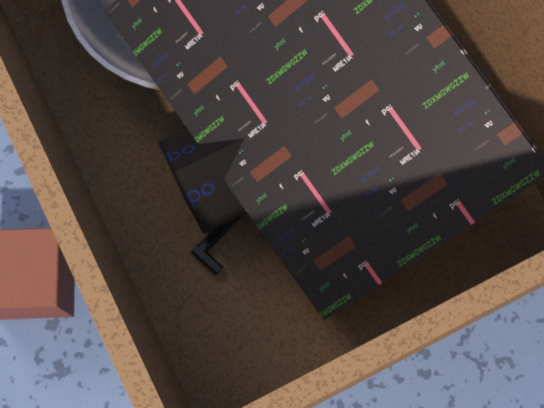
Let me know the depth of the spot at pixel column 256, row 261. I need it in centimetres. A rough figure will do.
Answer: 52 centimetres.
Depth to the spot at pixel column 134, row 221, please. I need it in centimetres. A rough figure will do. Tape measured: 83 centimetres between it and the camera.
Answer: 83 centimetres.
